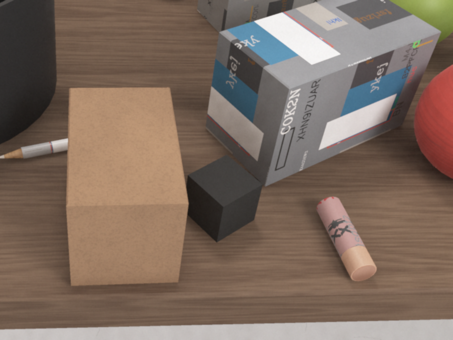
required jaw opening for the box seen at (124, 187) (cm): 5.6
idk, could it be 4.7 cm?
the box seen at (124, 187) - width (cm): 5.6
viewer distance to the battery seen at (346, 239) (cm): 34.7
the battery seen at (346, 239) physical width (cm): 1.4
